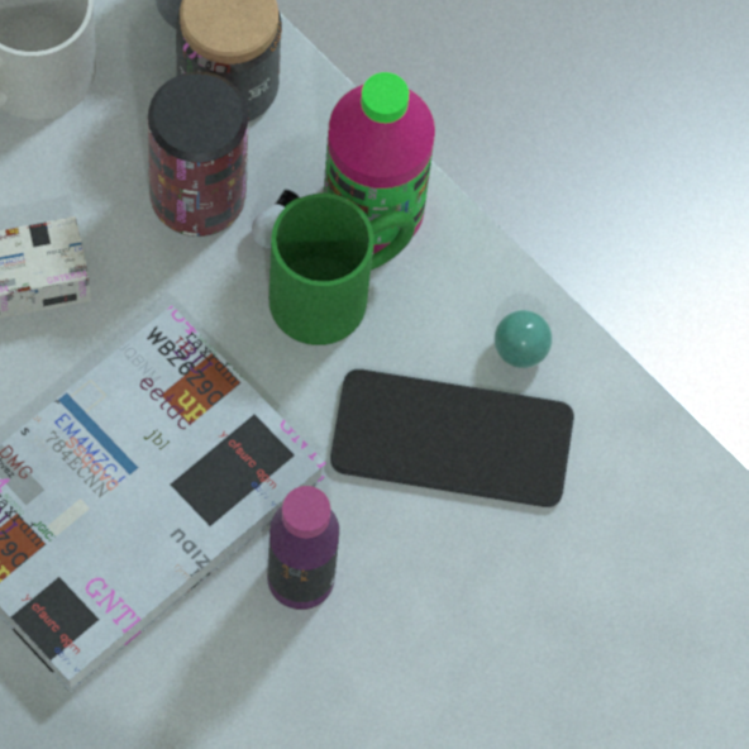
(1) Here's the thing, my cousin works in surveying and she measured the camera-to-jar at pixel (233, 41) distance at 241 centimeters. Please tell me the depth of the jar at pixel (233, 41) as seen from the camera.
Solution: 241 centimeters.
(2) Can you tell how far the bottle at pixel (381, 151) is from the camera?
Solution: 235 centimeters.
